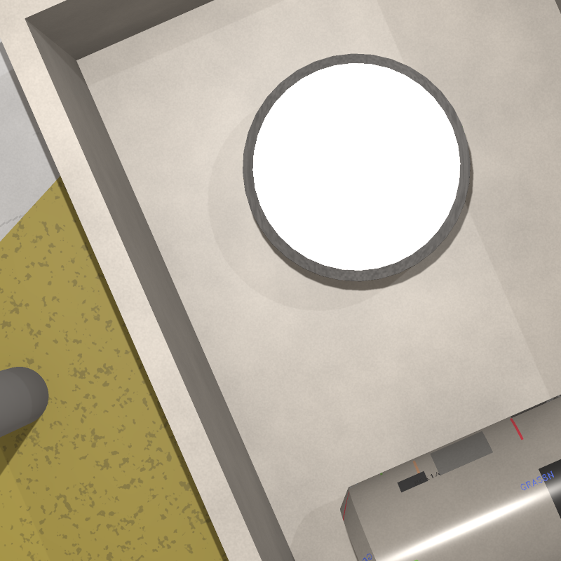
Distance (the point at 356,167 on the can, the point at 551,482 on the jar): 136 millimetres
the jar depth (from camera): 656 millimetres
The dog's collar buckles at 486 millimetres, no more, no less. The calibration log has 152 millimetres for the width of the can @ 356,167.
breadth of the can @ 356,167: 152 millimetres
